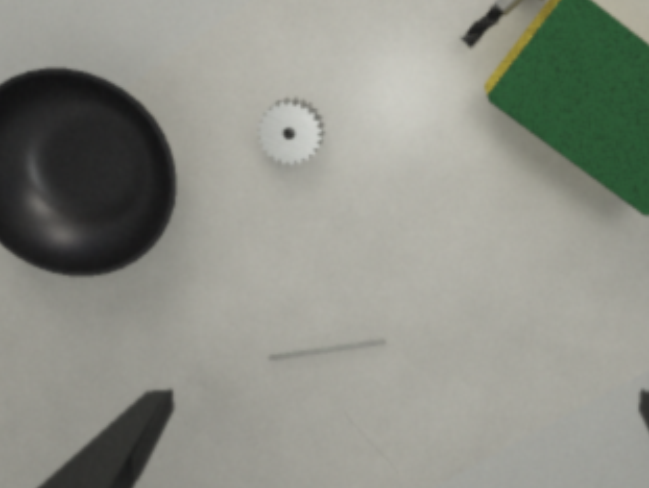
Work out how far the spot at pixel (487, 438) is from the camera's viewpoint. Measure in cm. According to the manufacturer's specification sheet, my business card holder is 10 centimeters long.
Roughly 49.6 centimeters from the viewpoint.
